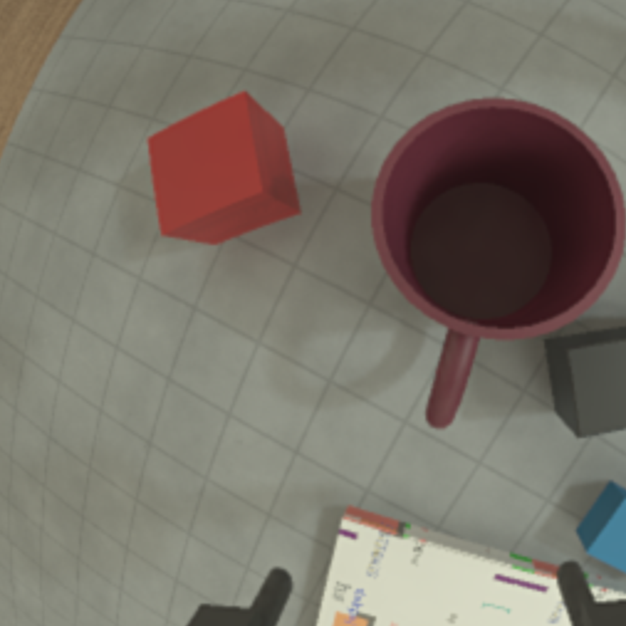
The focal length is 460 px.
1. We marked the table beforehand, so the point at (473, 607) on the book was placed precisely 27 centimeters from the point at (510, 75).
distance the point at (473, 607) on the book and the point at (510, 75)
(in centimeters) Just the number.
27
